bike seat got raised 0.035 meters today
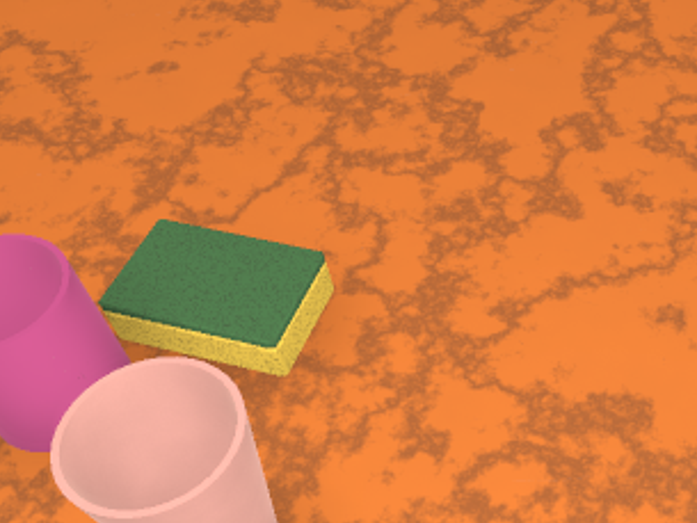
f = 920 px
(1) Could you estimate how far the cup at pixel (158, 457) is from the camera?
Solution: about 0.406 meters
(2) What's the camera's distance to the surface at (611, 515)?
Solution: about 0.395 meters
